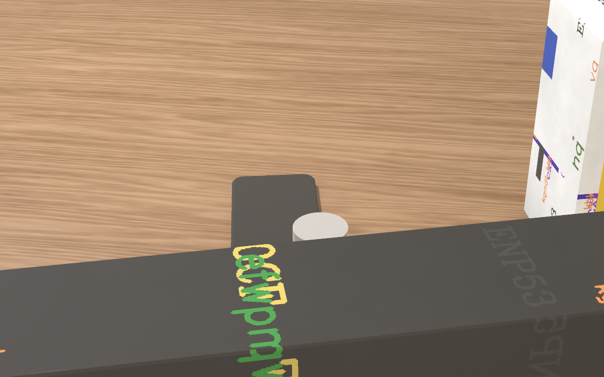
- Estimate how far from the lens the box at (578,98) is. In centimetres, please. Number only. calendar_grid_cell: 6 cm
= 62.7
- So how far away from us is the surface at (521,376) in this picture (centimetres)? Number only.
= 31.4
